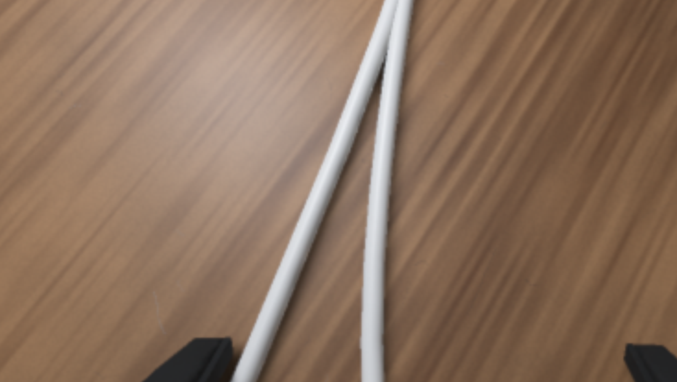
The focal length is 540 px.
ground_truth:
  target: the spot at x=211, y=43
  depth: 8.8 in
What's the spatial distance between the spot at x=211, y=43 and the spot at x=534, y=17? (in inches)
I get 5 in.
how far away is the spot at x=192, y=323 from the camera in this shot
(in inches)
7.5 in from the camera.
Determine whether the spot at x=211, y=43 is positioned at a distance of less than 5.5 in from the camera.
no
